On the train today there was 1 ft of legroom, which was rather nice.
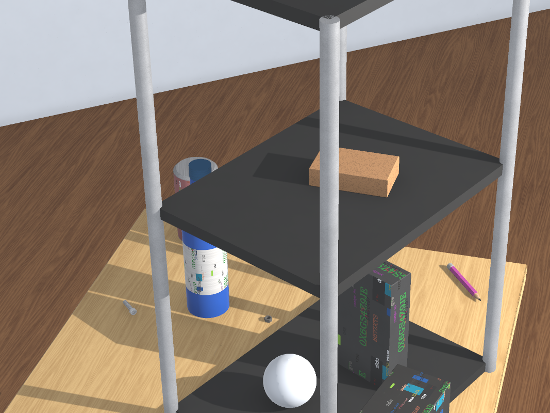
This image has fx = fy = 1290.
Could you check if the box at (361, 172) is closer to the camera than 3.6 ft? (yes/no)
No.
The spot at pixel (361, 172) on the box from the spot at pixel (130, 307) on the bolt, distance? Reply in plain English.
Somewhere around 1.6 ft.
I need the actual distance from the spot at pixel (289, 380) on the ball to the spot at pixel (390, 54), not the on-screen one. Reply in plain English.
About 9.6 ft.
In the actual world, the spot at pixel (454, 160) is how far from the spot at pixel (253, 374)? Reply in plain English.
~1.3 ft
